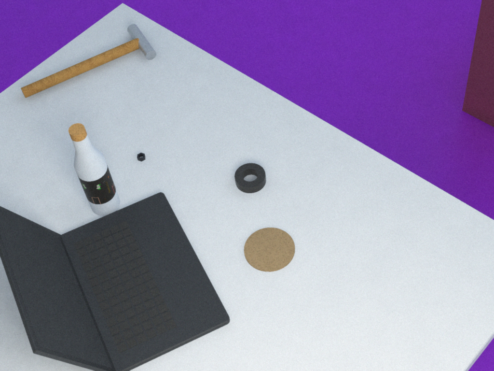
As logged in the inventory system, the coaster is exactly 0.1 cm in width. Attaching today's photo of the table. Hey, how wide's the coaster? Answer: That 0.1 cm doesn't fit this picture. I'd estimate 0.1 m.
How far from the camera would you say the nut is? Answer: 1.72 m
